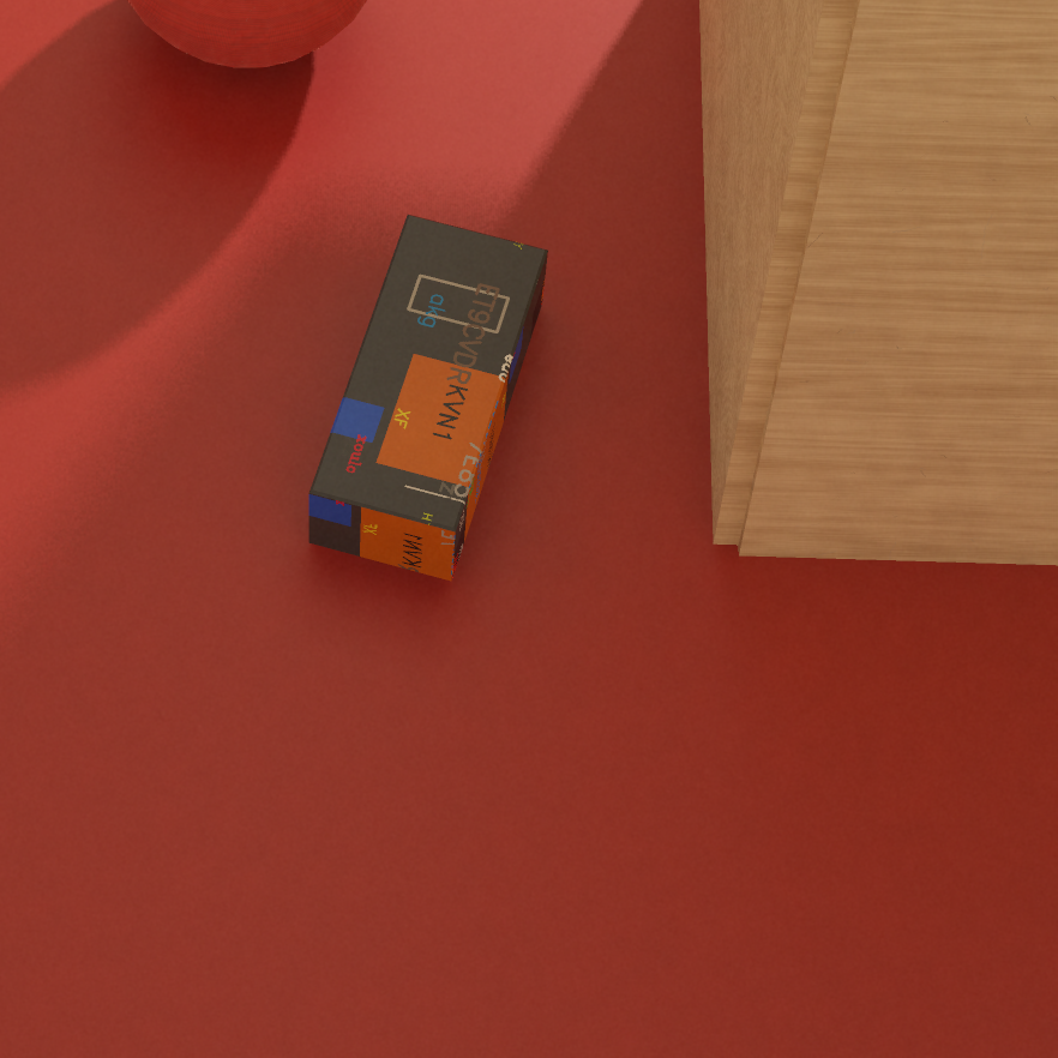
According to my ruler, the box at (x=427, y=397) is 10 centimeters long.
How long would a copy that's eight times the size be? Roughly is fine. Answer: 80 centimeters.
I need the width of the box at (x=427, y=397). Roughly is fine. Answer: Roughly 4 centimeters.
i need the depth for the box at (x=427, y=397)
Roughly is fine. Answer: Roughly 101 centimeters.
